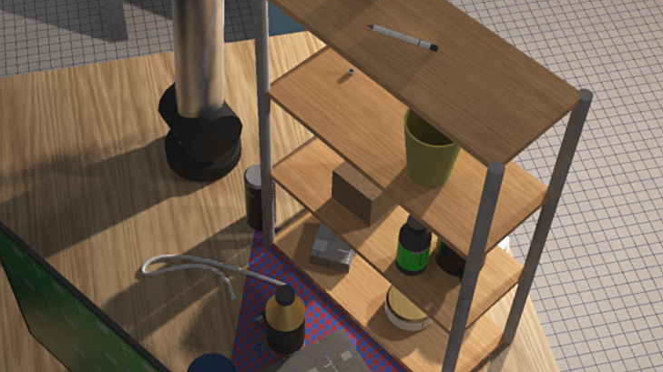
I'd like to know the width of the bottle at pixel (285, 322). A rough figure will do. 6 cm
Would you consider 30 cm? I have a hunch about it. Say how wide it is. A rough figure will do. 6 cm
